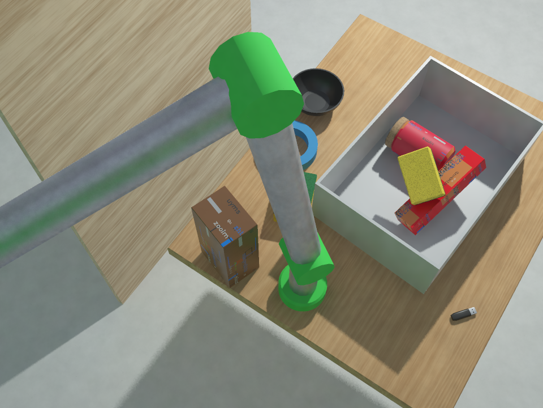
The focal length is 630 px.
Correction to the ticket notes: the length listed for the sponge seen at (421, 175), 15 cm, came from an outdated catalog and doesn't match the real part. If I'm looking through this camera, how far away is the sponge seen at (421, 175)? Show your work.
Physical size: about 9.5 cm
Opposite edges: (413, 151), (429, 200)
Size in the image = sqrt((429 - 413)^2 + (200 - 151)^2) = 52 px
Depth = focal length * physical size / size in the image = 630 * 9.5 / 52 = 115.1 cm
